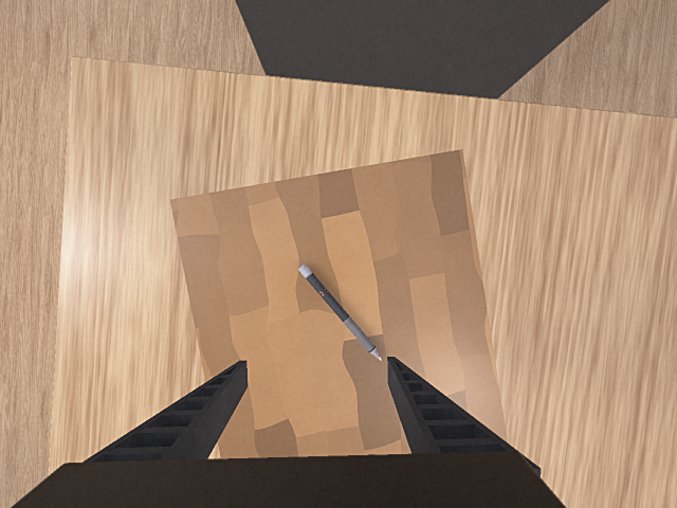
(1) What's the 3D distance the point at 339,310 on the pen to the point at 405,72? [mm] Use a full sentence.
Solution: Going straight from the point at 339,310 on the pen to the point at 405,72 covers 750 millimeters.
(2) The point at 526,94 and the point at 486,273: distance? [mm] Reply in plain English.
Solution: Straight-line distance, the point at 526,94 to the point at 486,273: 1217 millimeters.
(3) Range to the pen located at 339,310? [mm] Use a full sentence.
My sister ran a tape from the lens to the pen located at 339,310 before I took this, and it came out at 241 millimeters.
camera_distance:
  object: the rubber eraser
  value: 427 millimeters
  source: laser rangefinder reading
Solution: The distance from the camera to the pen located at 339,310 is 241 millimeters.
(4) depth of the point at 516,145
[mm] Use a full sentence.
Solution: Relative to the camera, the point at 516,145 sits at a depth of 245 millimeters.
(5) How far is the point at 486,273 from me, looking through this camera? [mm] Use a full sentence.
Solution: In camera coordinates, the point at 486,273 has a depth of 249 millimeters.
